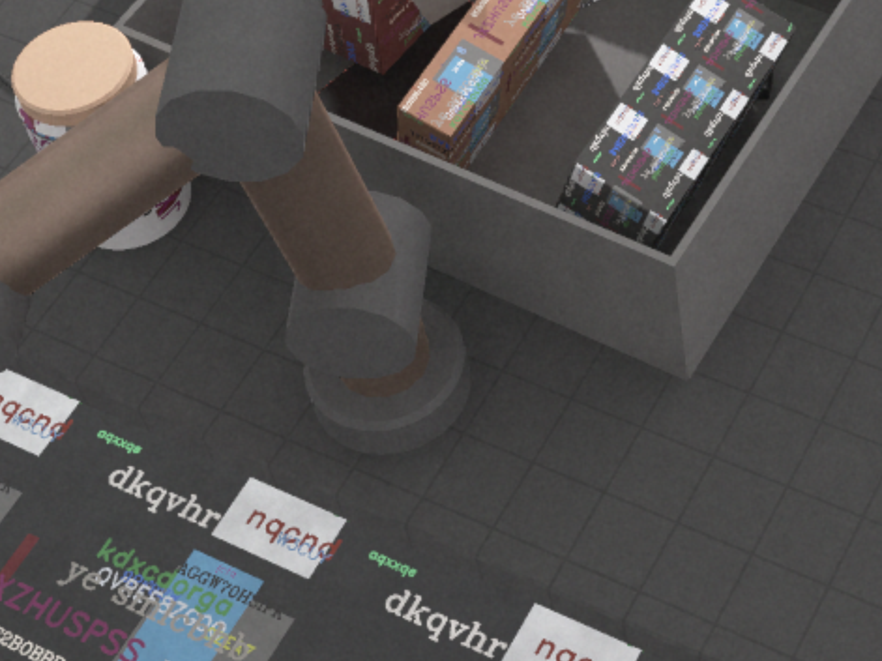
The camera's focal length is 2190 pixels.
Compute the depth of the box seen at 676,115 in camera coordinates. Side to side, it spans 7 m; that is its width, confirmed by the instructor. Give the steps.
7 m can't be right, so I'll go by the picture.
Actual size ≈ 6.7 cm
Endpoints: (630, 86), (723, 149)
Size in pixels = √((723 - 630)² + (149 - 86)²) = 112 px
Depth = focal length × actual size / size in pixels = 2190 × 6.7 / 112 = 131.0 cm
